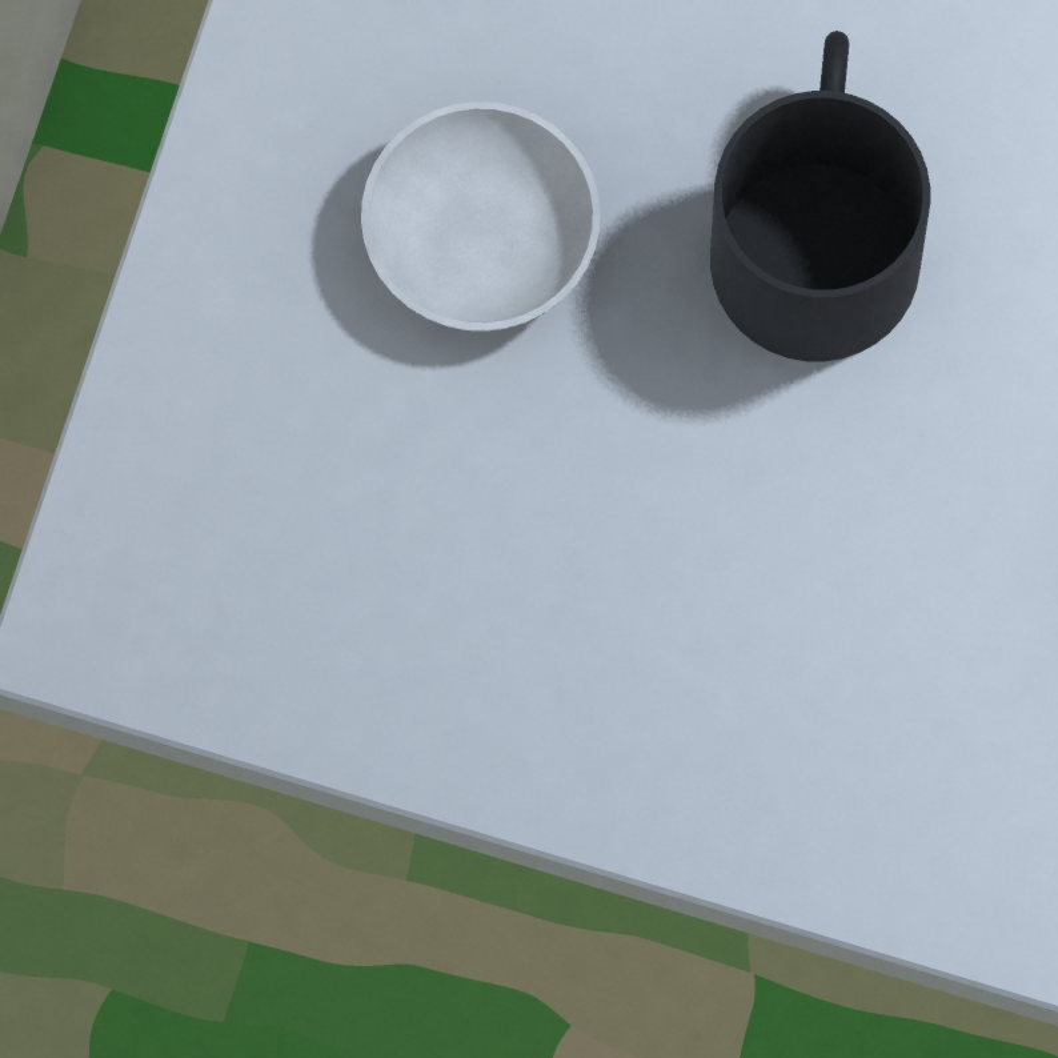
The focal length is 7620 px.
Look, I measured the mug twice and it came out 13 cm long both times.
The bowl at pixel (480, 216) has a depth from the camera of 302 cm.
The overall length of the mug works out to 13 cm.
